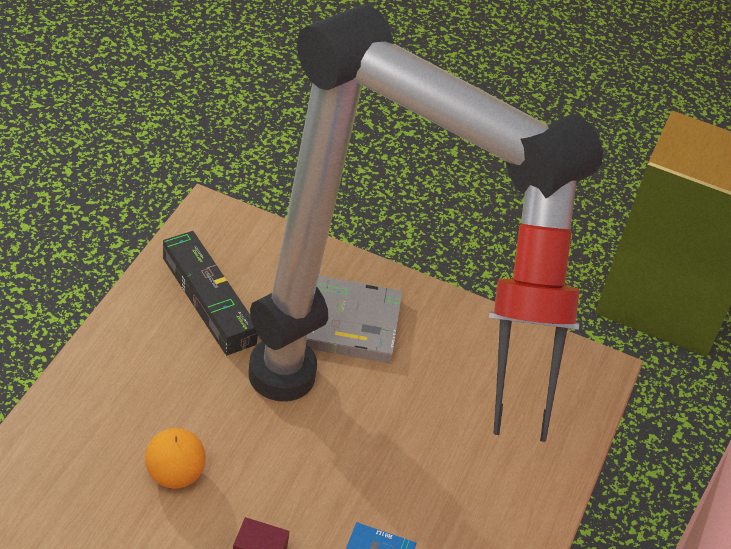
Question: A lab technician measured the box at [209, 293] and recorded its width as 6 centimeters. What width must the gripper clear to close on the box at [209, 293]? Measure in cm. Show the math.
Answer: True size ≈ 6.0 cm, as given
There's nothing to calculate: the width is 6.0 cm.
